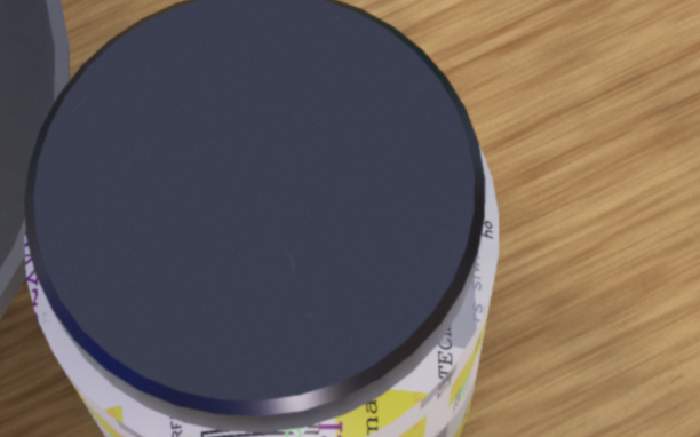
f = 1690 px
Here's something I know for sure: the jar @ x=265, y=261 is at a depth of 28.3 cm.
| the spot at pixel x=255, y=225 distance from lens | 28.5 cm |
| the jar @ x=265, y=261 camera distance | 28.3 cm |
